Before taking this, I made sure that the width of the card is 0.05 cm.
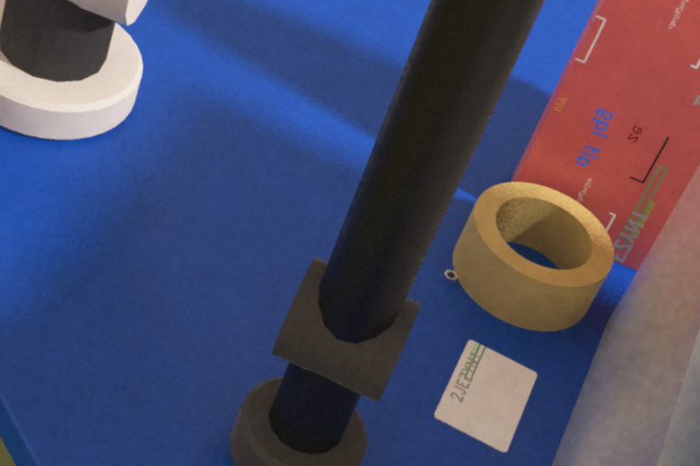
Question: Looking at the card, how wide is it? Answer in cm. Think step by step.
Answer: 0.05 cm can't be right, so I'll go by the picture.
Distance from the camera ≈ 107.8 cm
Edge pixels: (451, 379), (522, 412)
Span in the image = √((522 - 451)² + (412 - 379)²) = 78 px
Focal length ≈ 1560 px
True span = distance from the camera · span in the image / focal length = 107.8 · 78 / 1560 = 5.4 cm
